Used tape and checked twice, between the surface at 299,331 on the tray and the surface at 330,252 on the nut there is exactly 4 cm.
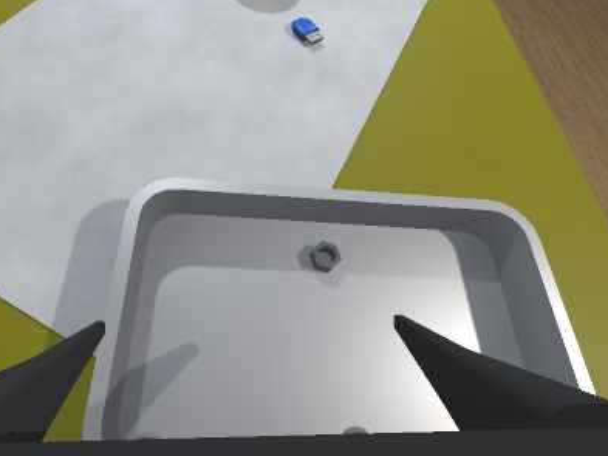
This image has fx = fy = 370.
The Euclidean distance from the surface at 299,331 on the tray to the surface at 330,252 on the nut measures 4 cm.
